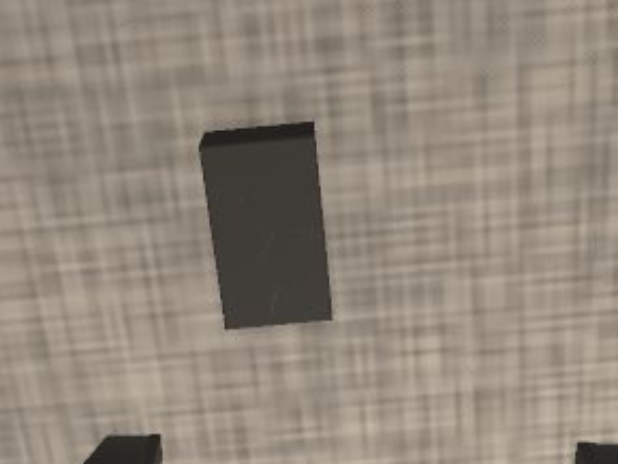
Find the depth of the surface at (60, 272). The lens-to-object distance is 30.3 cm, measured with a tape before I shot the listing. 30.3 cm
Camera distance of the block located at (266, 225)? 27.8 cm
